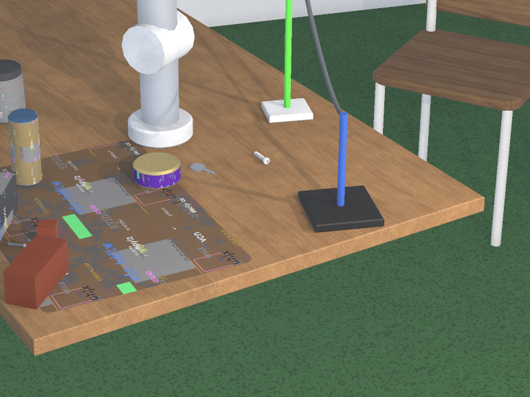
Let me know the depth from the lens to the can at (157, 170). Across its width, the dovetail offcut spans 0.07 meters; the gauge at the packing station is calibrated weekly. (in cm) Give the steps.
Actual size ≈ 8.3 cm
Opposite edges: (133, 171), (180, 171)
Size in the image = 180 − 133 = 47 px
Focal length ≈ 1440 px
Distance = focal length × actual size / size in the image = 1440 × 8.3 / 47 = 254.3 cm
